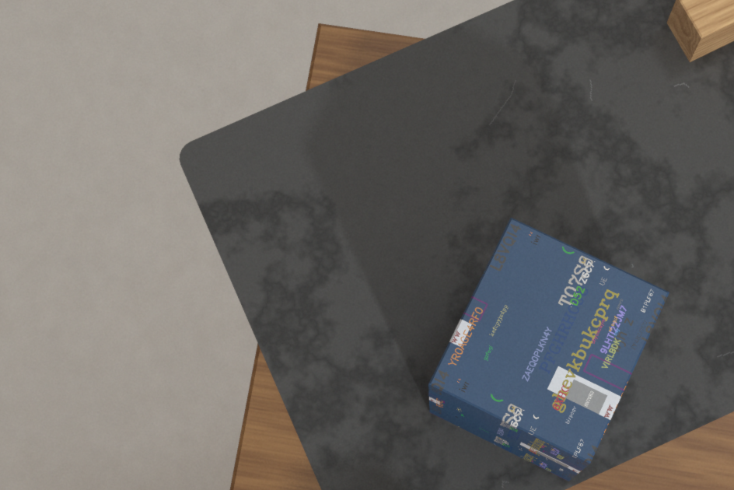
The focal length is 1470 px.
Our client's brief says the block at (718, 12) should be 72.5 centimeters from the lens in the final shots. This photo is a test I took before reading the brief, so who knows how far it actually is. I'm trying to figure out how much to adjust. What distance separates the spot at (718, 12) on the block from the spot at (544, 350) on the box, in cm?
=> roughly 20.4 cm
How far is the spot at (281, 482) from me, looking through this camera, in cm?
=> roughly 68.6 cm
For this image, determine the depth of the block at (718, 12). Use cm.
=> roughly 69.2 cm
